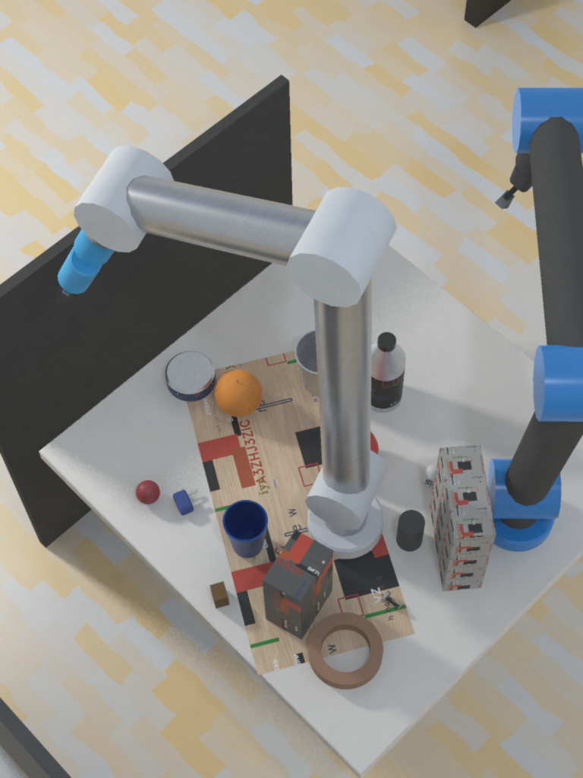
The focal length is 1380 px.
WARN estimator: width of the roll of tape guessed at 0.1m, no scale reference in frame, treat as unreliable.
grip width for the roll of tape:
0.11m
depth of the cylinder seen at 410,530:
2.15m
